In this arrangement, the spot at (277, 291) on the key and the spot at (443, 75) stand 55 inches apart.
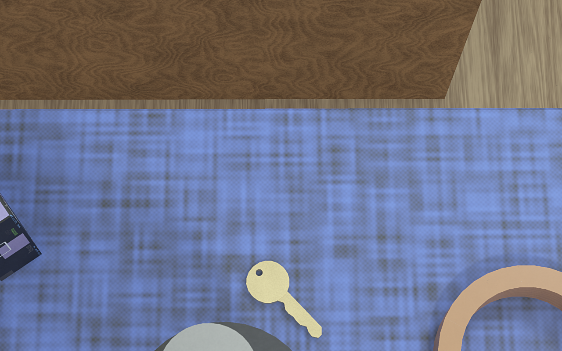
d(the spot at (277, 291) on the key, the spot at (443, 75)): 55 inches
